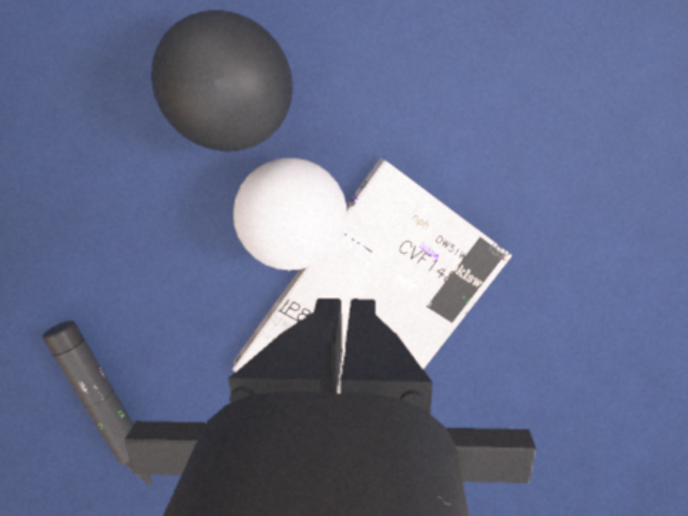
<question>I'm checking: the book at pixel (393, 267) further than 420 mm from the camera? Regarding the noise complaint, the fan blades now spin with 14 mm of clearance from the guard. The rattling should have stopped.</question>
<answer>nope</answer>
